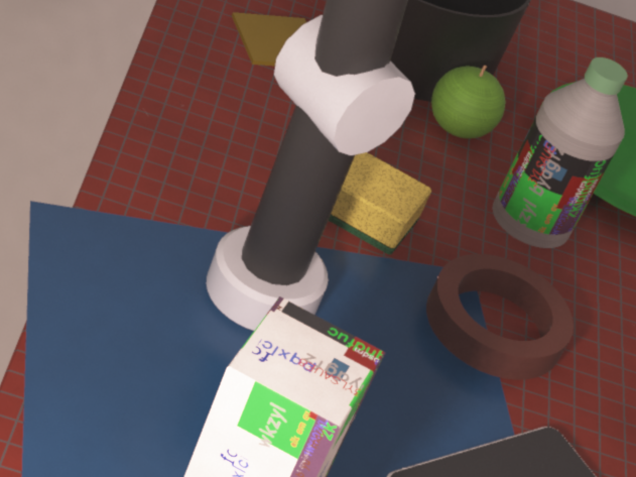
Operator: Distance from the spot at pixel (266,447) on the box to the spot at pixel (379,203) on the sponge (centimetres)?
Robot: 42.7
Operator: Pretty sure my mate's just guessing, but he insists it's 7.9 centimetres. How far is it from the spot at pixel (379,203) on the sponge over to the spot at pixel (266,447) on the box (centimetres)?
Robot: 42.7
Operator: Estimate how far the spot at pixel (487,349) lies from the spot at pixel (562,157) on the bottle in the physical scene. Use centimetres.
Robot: 18.4
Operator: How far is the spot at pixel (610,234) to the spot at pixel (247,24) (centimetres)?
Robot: 36.5
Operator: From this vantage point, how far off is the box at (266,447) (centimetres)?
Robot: 85.3
